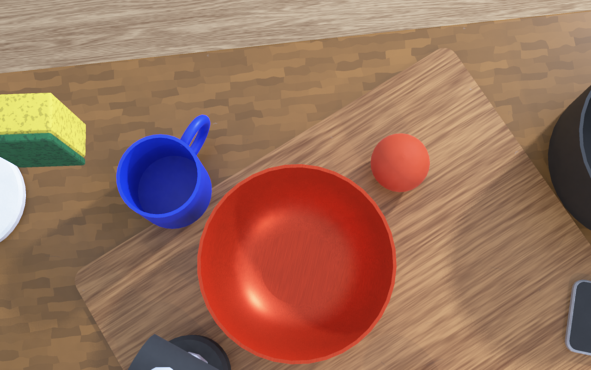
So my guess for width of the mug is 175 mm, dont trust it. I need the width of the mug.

81 mm

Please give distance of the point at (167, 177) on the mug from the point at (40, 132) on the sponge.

216 mm

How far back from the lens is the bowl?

730 mm

